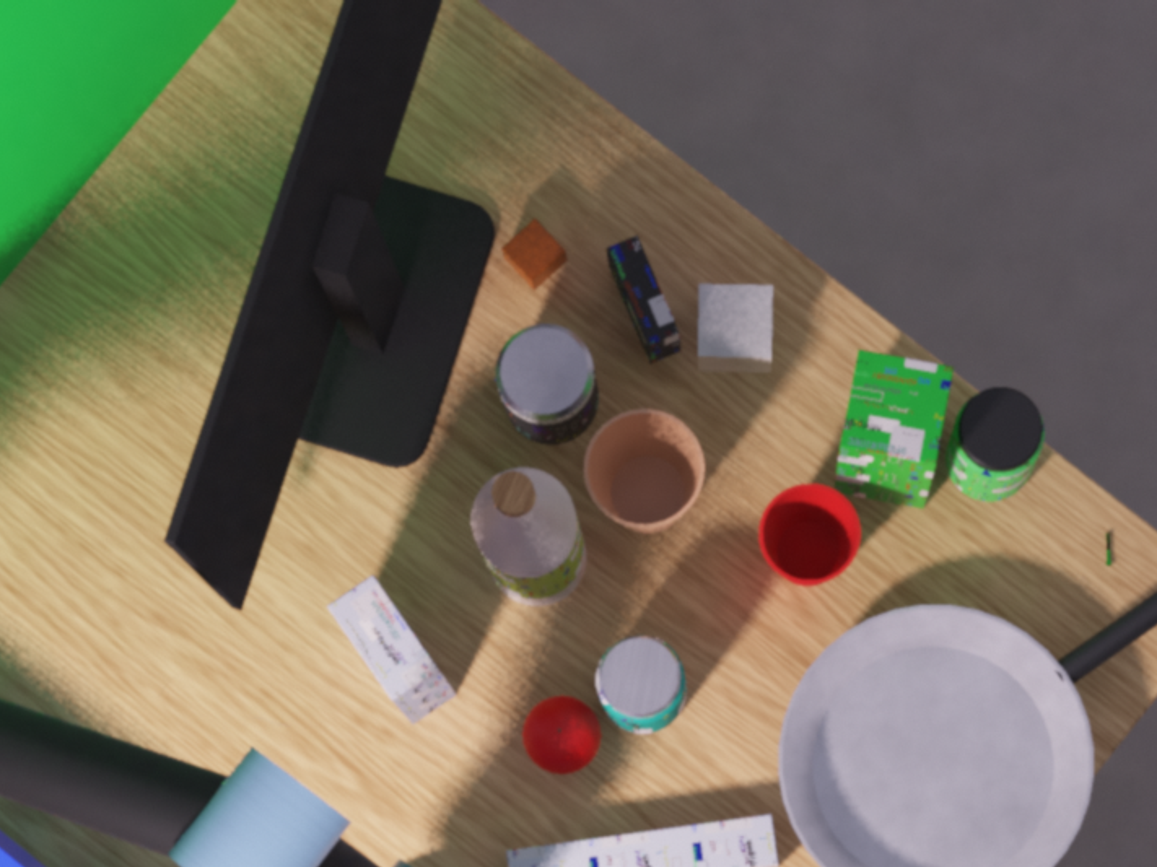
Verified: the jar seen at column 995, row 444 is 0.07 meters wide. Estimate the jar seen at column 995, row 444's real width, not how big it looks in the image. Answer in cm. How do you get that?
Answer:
Physical span ≈ 7.0 cm (as stated)
So the width is 7.0 cm.
